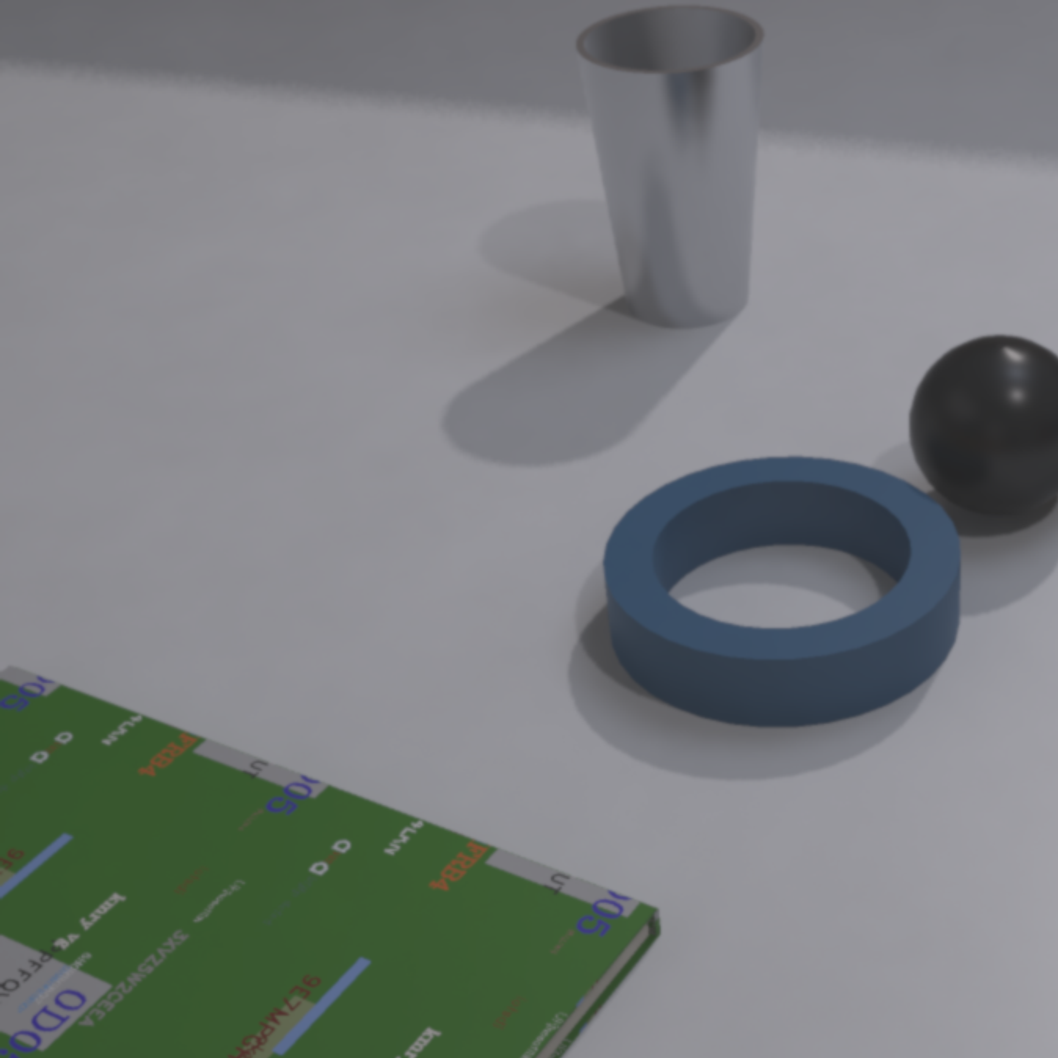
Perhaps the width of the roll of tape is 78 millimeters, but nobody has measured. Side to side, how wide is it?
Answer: 101 millimeters.
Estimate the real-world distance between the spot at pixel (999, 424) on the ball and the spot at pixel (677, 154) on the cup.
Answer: 176 millimeters.
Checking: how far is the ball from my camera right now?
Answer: 614 millimeters.
